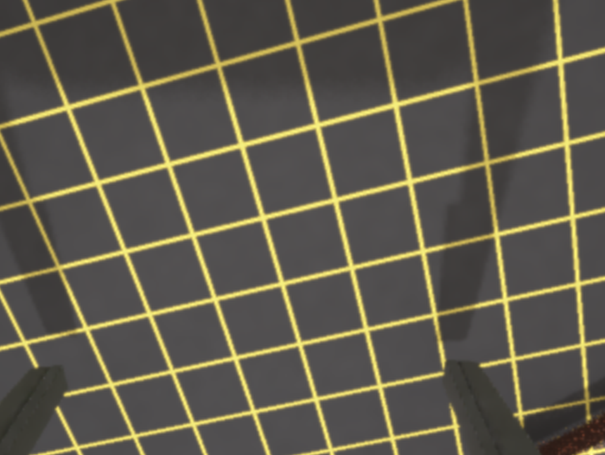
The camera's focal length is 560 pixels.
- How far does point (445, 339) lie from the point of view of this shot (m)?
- Depth: 0.1 metres.
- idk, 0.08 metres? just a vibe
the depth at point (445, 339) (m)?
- Its depth is about 0.1 metres.
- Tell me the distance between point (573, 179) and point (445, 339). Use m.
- Close to 0.04 metres.
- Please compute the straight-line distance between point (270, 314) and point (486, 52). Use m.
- 0.06 metres or so.
